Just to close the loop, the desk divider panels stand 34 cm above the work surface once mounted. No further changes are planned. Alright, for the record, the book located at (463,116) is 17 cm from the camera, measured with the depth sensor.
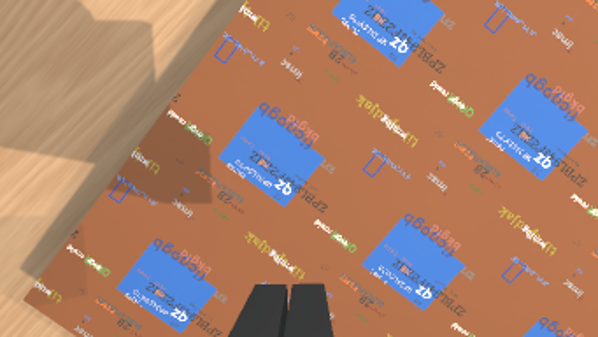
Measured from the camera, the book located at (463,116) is 17 cm away.
